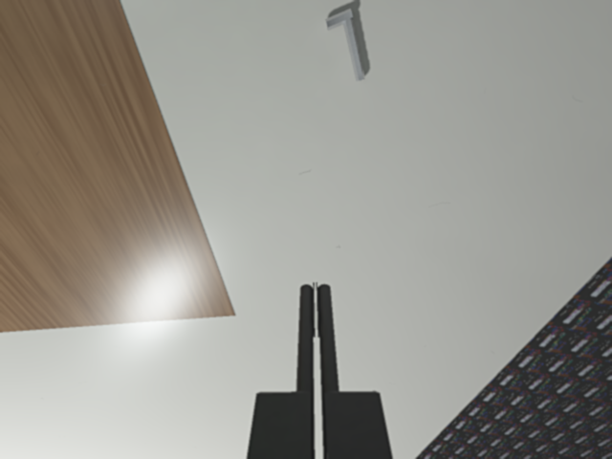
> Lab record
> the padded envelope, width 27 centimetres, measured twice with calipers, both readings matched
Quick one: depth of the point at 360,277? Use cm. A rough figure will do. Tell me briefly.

Looks like 30 centimetres.

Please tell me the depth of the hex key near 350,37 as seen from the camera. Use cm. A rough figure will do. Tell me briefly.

About 18 centimetres.

